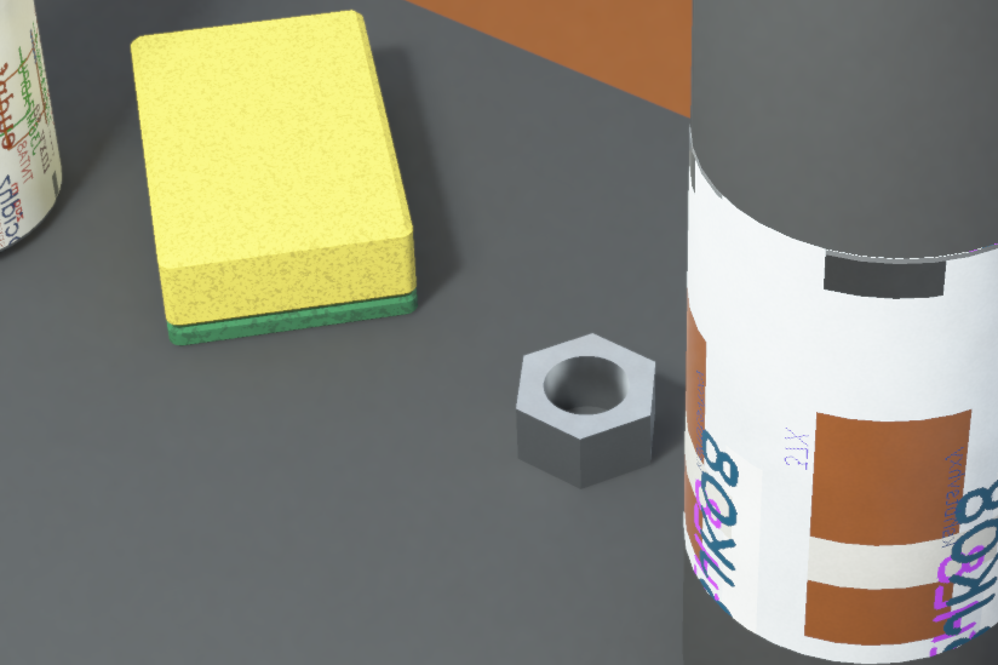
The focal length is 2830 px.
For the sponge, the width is 63 millimeters.
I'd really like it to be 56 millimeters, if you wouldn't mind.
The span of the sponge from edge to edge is 63 millimeters.
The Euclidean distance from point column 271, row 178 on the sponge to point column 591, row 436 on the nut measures 116 millimeters.
